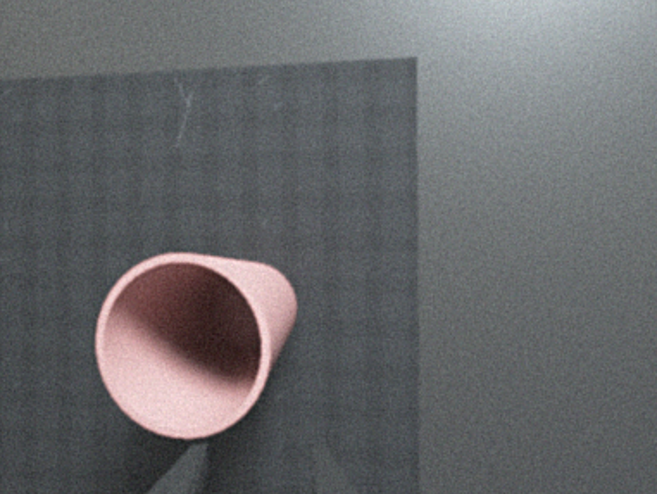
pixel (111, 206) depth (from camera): 35 cm
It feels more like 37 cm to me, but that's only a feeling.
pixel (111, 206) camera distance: 35 cm
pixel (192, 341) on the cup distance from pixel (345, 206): 11 cm
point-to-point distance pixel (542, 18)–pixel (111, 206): 25 cm
